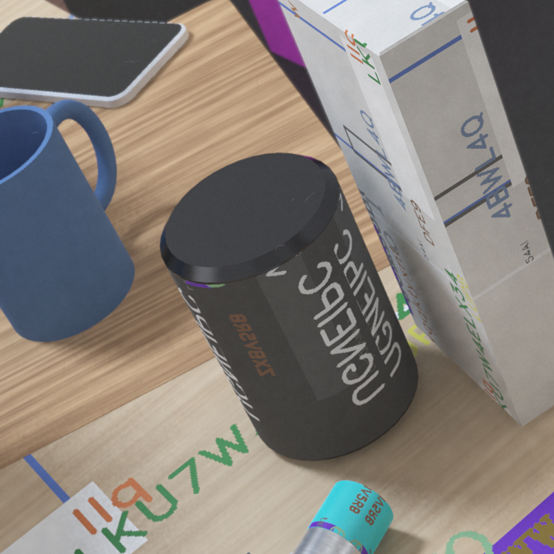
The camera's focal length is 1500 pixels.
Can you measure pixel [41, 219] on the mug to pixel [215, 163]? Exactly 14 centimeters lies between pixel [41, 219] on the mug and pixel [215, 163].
14 centimeters

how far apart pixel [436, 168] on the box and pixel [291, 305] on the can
8.5 centimeters

